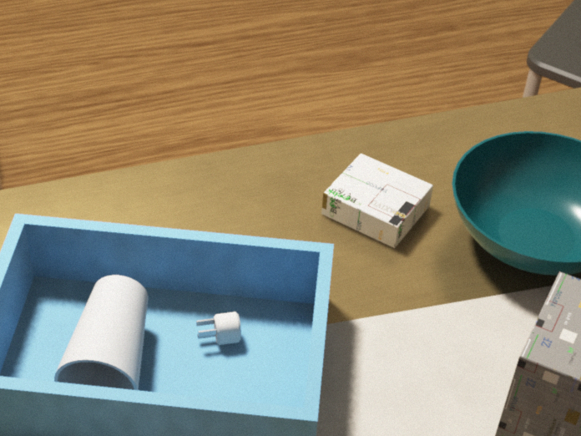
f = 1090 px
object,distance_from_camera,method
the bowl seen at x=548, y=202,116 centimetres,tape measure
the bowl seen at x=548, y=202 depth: 116 centimetres.
